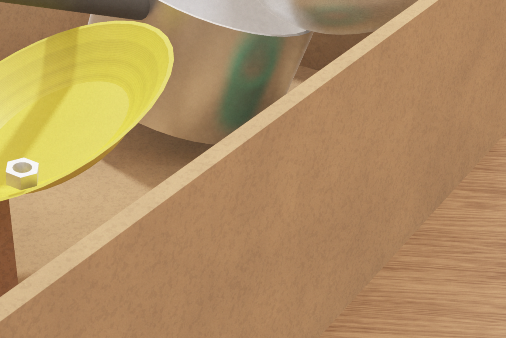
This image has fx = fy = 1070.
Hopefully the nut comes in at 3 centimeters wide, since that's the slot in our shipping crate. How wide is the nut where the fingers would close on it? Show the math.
Depth ≈ 56.0 cm
Edges: (6, 173), (38, 173)
Span in pixels = 38 - 6 = 32 px
Real span = depth · span in pixels / focal length = 56.0 · 32 / 1070 = 1.7 cm
